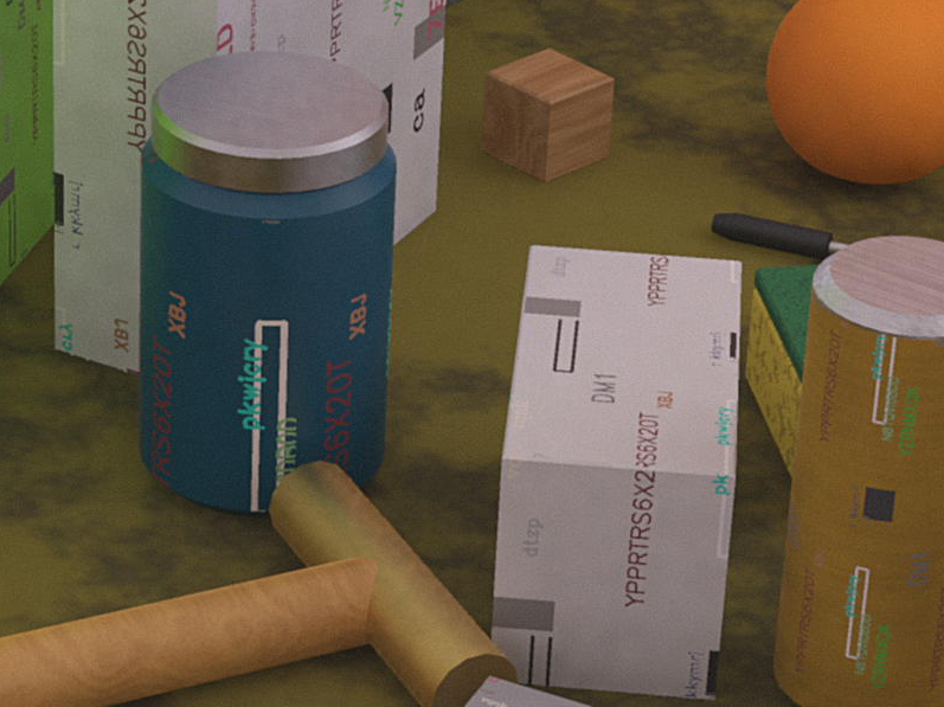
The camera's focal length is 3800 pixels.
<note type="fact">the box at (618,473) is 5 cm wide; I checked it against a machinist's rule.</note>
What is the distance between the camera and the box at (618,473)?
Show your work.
Real size = 5.0 cm (given)
Endpoints: (503, 462), (734, 481)
Apparent size = sqrt((734 - 503)**2 + (481 - 462)**2) = 232 px
Distance = focal length * real size / apparent size = 3800 * 5.0 / 232 = 81.9 cm
